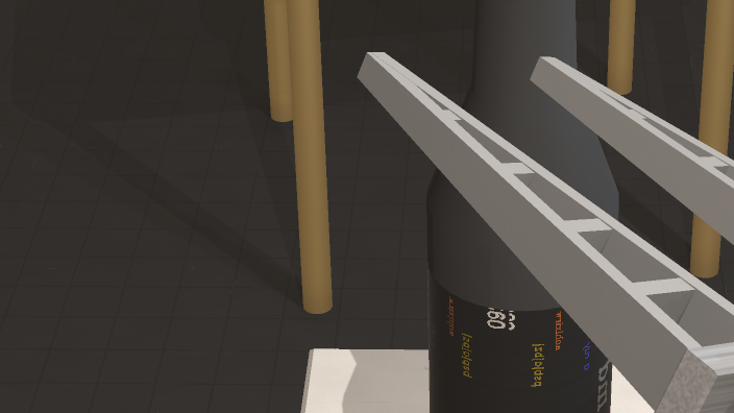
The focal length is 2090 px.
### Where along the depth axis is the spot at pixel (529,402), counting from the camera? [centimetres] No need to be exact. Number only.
65

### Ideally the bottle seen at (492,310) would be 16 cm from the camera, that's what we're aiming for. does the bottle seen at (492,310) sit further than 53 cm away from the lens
Yes

